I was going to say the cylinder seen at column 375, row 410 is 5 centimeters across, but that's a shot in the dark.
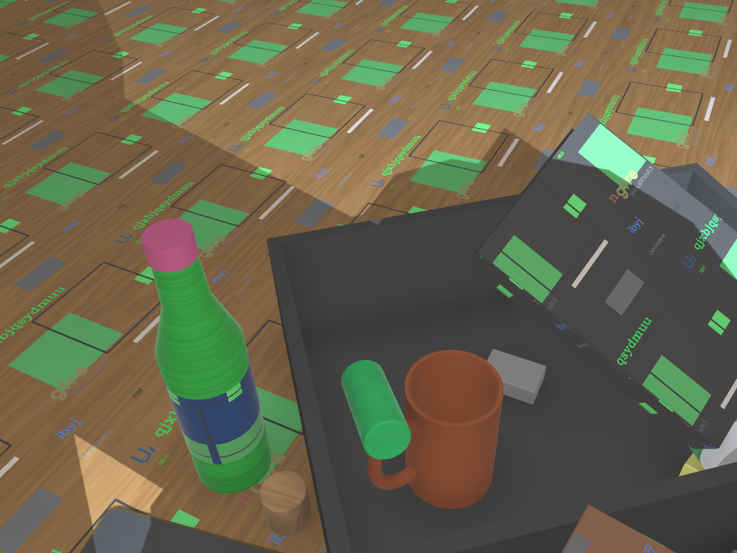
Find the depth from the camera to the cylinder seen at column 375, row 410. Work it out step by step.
True size ≈ 3.0 cm
Opposite edges: (353, 417), (397, 401)
Size in the image = √((397 − 353)² + (417 − 401)²) = 47 px
Focal length ≈ 690 px
Distance = focal length × true size / size in the image = 690 × 3.0 / 47 = 44.0 cm
